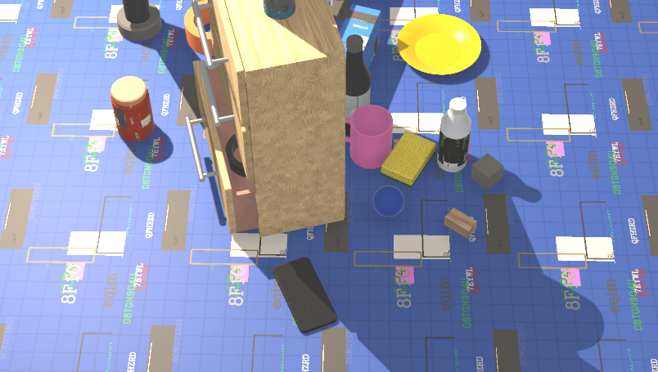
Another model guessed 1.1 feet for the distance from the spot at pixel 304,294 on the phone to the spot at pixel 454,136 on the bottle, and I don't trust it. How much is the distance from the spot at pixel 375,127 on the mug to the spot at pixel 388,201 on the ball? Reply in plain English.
Straight-line distance, the spot at pixel 375,127 on the mug to the spot at pixel 388,201 on the ball: 0.6 feet.
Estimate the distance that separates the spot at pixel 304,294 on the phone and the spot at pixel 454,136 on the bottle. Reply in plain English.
As the crow flies, the spot at pixel 304,294 on the phone to the spot at pixel 454,136 on the bottle is 1.3 feet.
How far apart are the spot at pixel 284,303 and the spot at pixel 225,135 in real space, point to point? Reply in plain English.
Taking depth into account, the spot at pixel 284,303 and the spot at pixel 225,135 are 1.3 feet apart.
